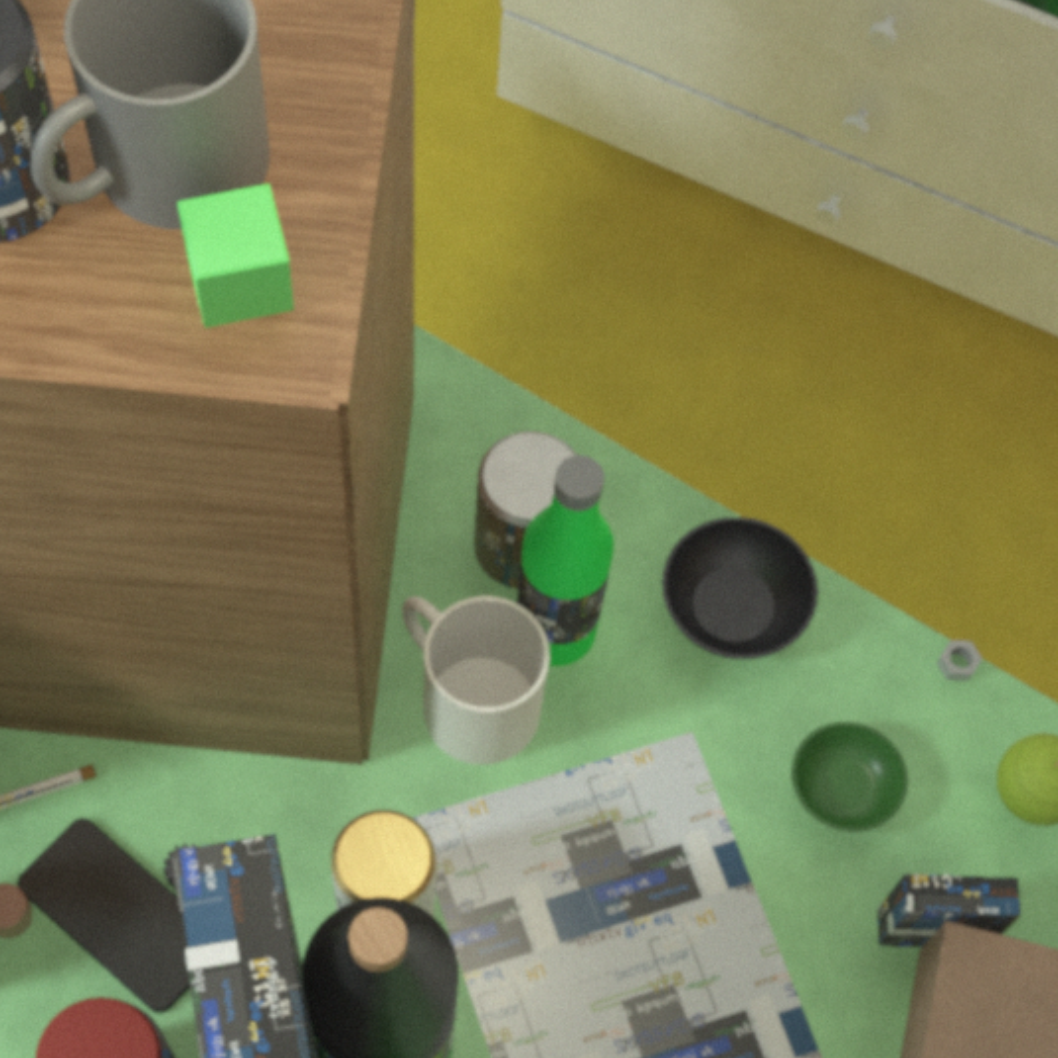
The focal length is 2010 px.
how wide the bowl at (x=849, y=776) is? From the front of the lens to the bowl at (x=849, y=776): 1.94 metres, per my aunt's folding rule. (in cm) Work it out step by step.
Depth ≈ 194.0 cm (your figure)
Opposite edges: (792, 777), (906, 777)
Size in pixels = 906 - 792 = 114 px
True size = depth × size in pixels / focal length = 194.0 × 114 / 2010 = 11.0 cm
